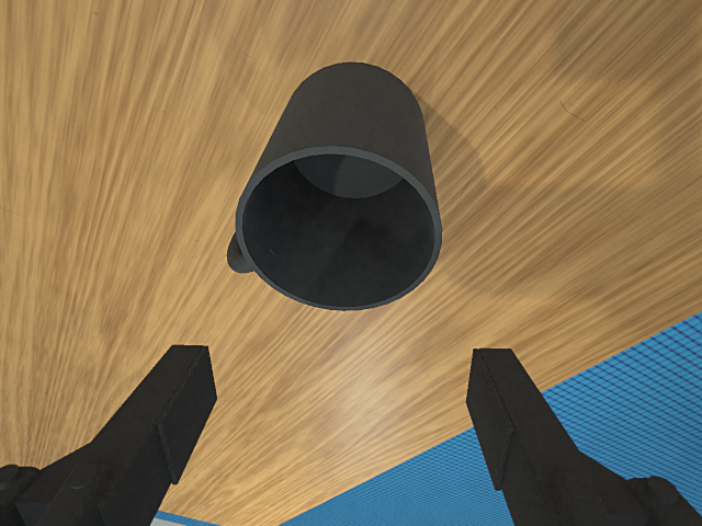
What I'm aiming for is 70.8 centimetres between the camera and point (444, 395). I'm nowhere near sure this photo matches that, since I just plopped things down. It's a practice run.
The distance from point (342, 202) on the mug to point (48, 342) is 37.6 centimetres.
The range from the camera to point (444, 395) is 44.3 centimetres.
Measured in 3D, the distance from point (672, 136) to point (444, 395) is 31.5 centimetres.
